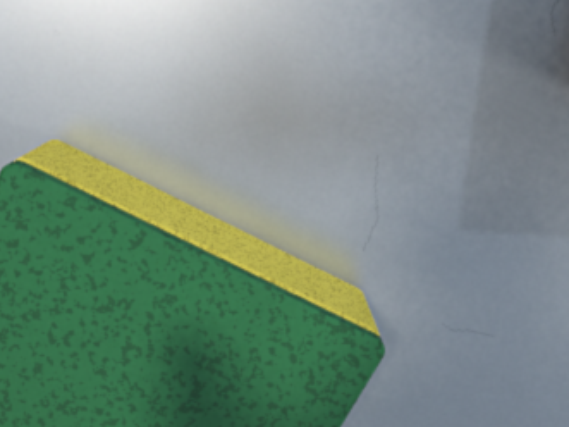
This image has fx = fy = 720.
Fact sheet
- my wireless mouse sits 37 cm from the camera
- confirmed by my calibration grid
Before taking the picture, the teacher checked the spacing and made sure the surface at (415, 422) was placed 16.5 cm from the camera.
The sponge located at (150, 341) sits 12.7 cm from the camera.
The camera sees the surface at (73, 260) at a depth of 12.3 cm.
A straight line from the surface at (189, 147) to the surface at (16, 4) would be 4.4 cm long.
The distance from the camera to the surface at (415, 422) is 16.5 cm.
